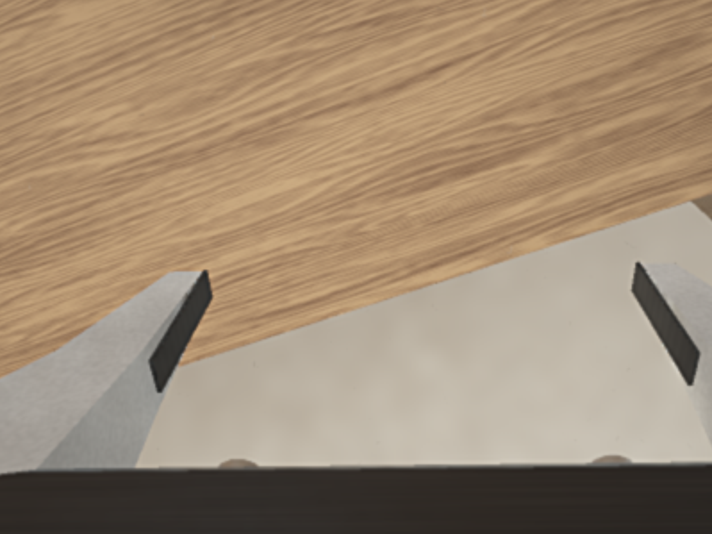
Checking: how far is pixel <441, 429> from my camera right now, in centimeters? Pixel <441, 429> is at a depth of 64.4 cm.
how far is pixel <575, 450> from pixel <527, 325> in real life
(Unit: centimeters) The vector from pixel <527, 325> to pixel <575, 450> has a length of 19.4 cm.
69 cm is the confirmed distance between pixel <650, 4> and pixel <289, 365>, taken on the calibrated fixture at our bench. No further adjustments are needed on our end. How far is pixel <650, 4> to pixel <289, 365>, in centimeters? Measured in 3D, the distance from pixel <650, 4> to pixel <289, 365> is 69 cm.
